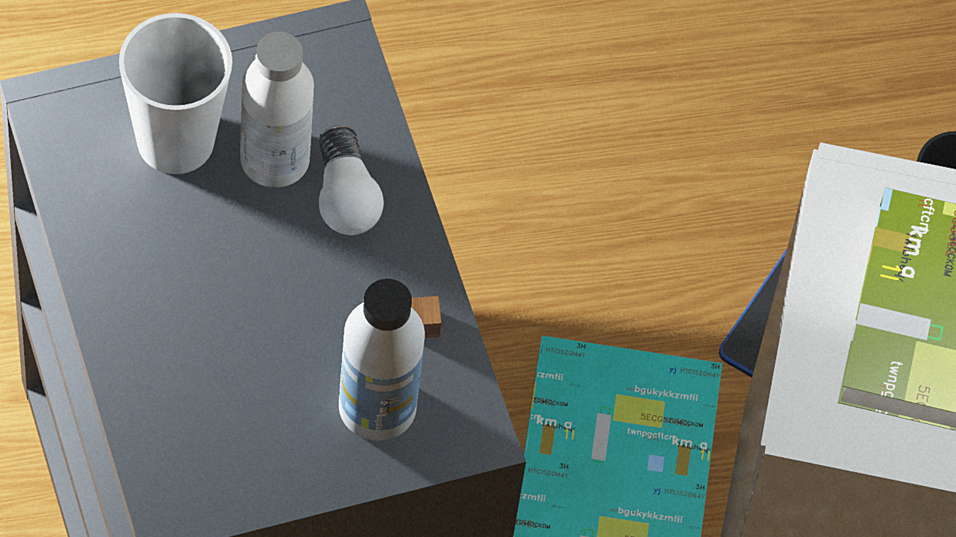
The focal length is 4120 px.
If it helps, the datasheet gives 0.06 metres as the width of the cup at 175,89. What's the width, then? 0.06 metres wide.
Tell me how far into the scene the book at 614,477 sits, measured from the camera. 2.79 metres.
